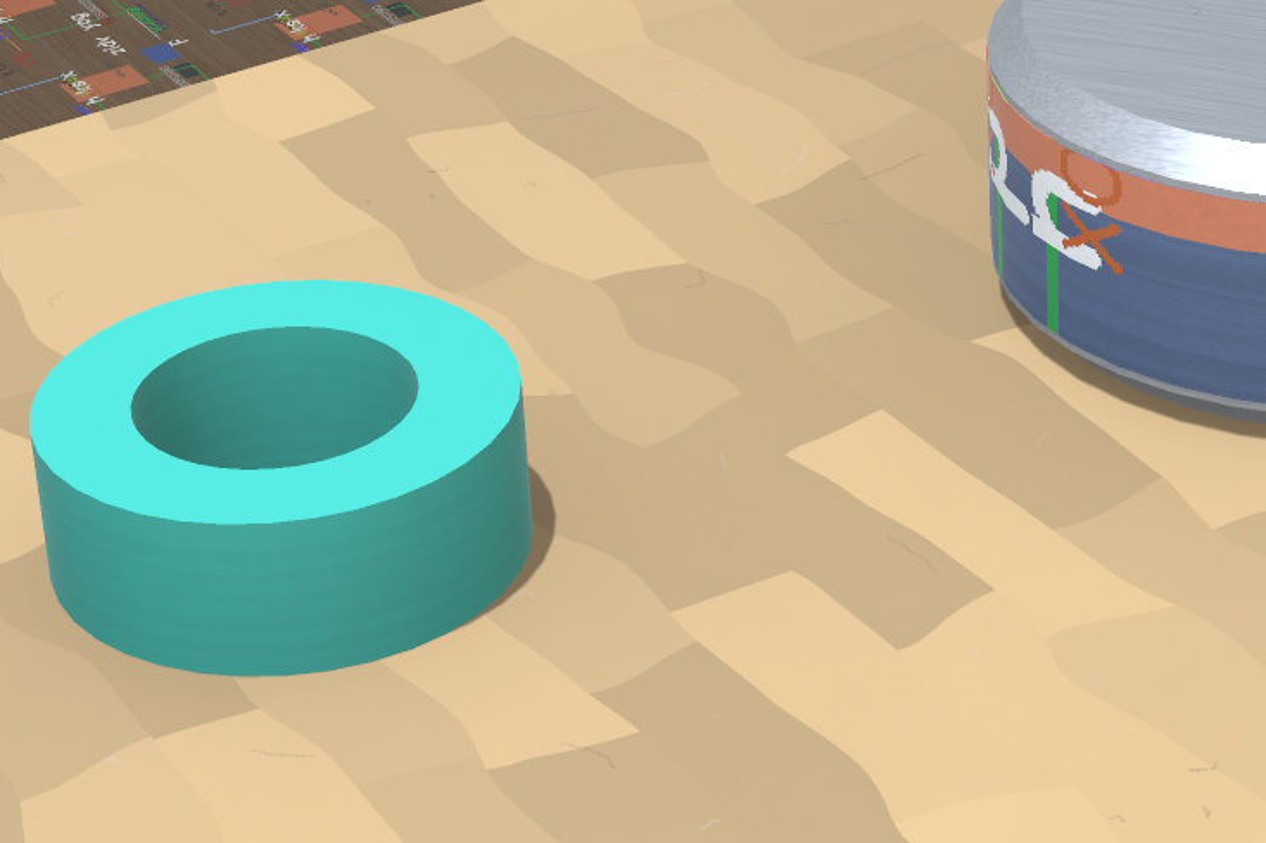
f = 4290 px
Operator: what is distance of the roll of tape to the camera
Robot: approximately 45 cm
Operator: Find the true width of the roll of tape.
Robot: approximately 5.3 cm
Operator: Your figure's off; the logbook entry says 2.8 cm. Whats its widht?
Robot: 2.8 cm
